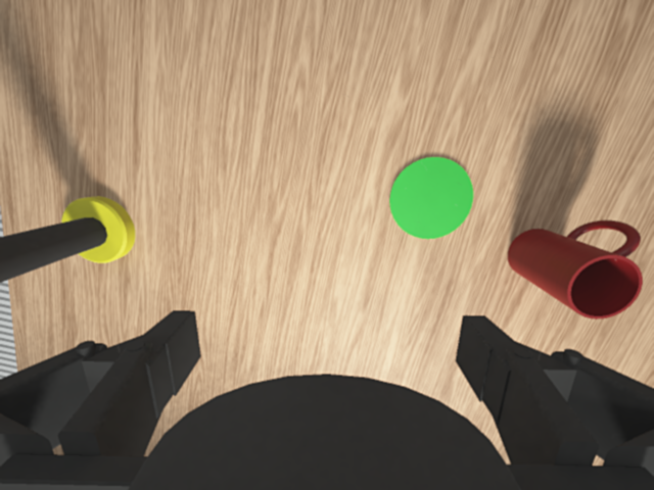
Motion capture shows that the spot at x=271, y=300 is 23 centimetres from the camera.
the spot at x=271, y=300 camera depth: 23 centimetres
